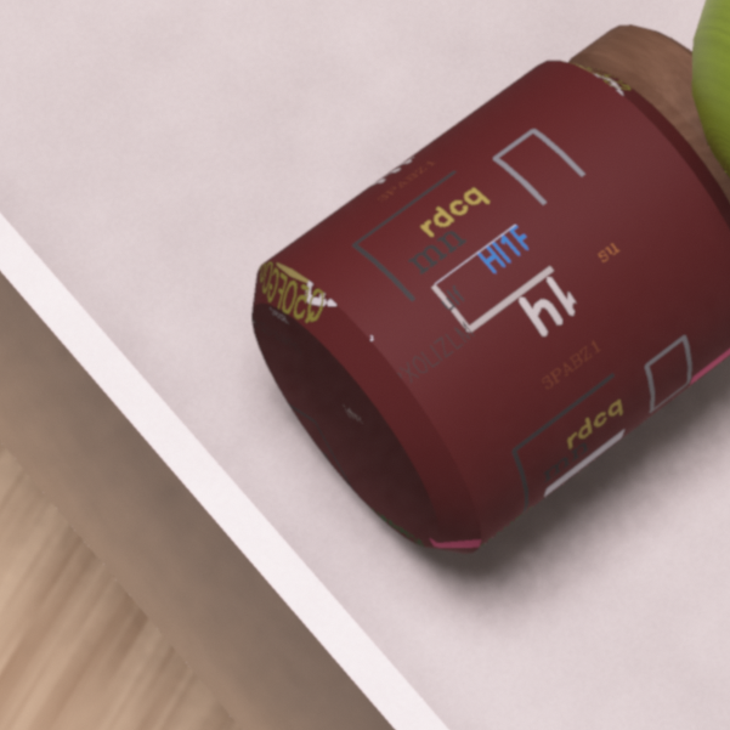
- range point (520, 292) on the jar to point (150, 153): 0.13 m
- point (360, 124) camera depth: 0.762 m
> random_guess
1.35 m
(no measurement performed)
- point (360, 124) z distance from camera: 0.762 m
